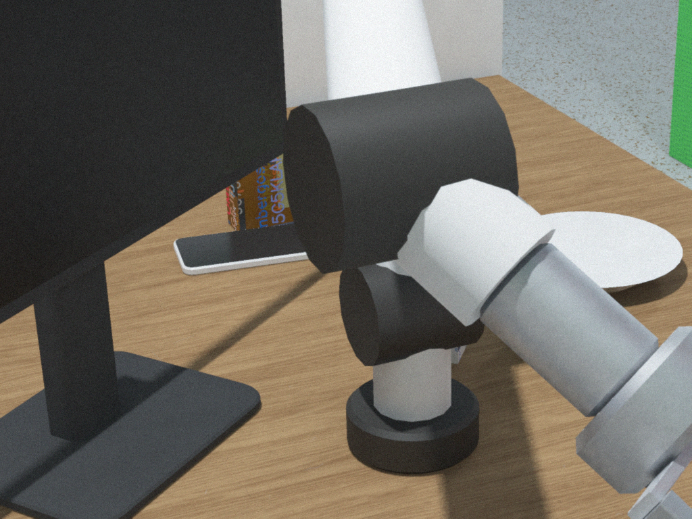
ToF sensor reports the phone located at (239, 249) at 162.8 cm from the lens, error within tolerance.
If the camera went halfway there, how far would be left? 81.4 cm
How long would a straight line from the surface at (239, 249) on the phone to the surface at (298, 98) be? 52.8 cm
